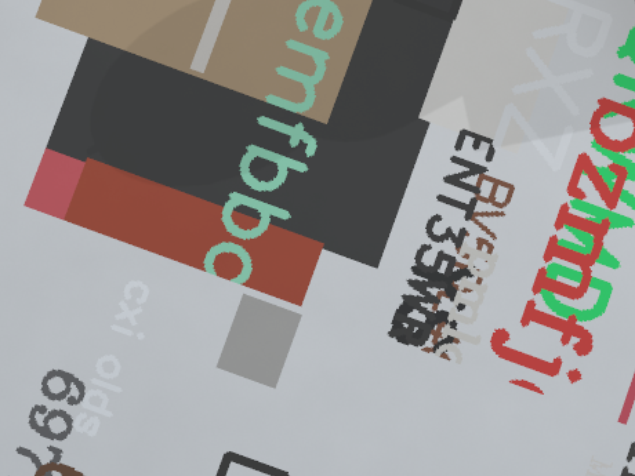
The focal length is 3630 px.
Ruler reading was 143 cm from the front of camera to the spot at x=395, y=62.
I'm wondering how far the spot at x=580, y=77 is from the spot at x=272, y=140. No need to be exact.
12 cm.
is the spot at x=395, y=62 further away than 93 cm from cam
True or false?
True.
